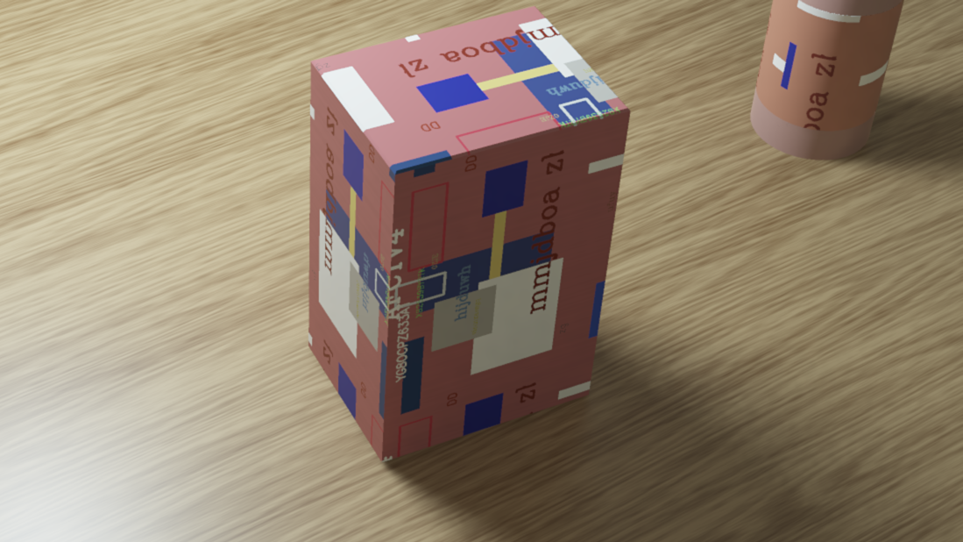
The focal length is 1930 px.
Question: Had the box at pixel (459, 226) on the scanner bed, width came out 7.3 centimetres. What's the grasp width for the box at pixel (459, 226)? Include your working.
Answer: True size ≈ 7.3 cm (from the question)
There's nothing to calculate: the width is 7.3 cm.
